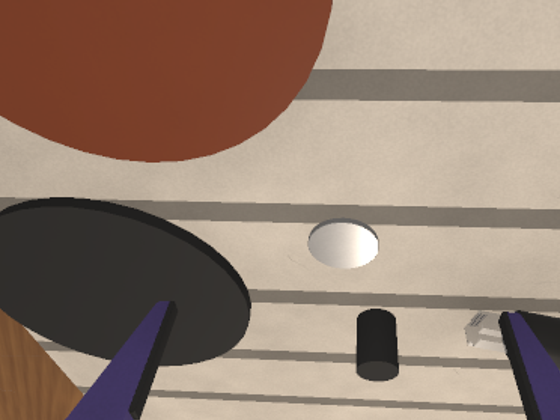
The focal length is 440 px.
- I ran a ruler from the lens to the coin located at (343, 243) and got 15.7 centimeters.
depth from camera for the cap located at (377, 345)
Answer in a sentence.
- The camera sees the cap located at (377, 345) at a depth of 17.5 centimeters.
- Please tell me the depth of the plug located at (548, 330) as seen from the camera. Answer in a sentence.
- The plug located at (548, 330) sits 16.5 centimeters from the camera.
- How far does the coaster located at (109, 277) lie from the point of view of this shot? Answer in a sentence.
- The depth of the coaster located at (109, 277) is 18.7 centimeters.
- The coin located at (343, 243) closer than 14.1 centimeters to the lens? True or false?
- False.
